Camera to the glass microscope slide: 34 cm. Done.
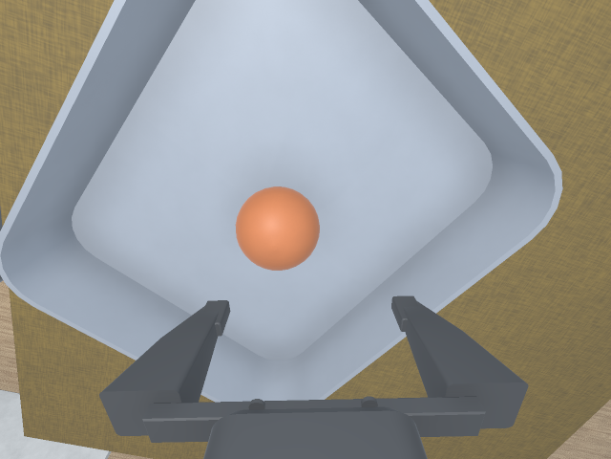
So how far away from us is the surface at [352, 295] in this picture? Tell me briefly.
Roughly 31 cm from the viewpoint.
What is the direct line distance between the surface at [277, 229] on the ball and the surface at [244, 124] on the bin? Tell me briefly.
Somewhere around 9.4 cm.
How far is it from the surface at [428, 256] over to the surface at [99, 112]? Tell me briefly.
27.6 cm or so.
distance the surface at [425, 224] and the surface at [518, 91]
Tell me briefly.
They're about 12.4 cm apart.
